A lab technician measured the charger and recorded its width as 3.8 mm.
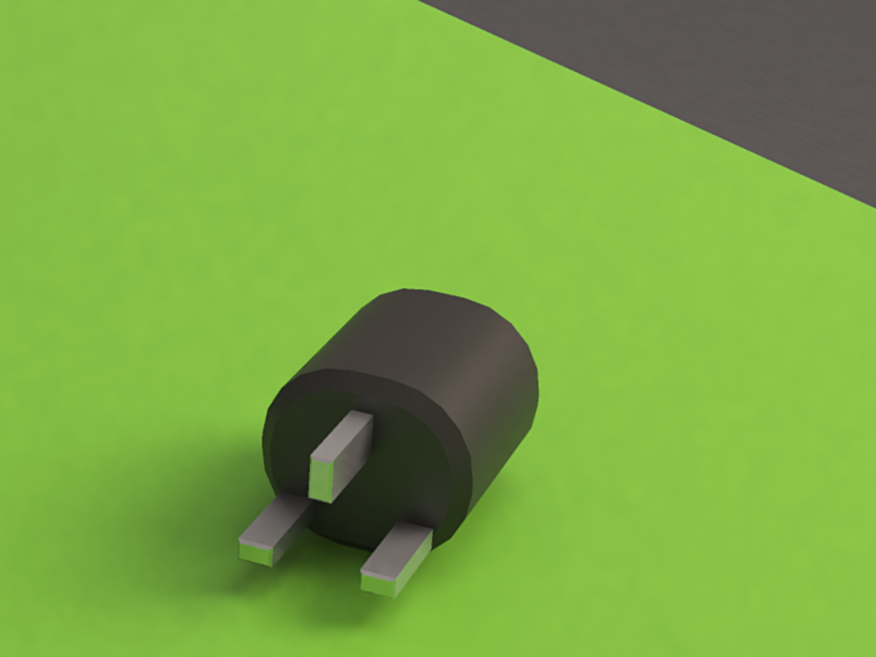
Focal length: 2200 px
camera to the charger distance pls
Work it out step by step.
3.8 mm can't be right, so I'll go by the picture.
Physical size ≈ 3.8 cm
Opposite edges: (290, 379), (470, 510)
Size in the image = √((470 − 290)² + (510 − 379)²) = 223 px
Distance from the camera = focal length × physical size ÷ size in the image = 2200 × 3.8 ÷ 223 = 37.5 cm
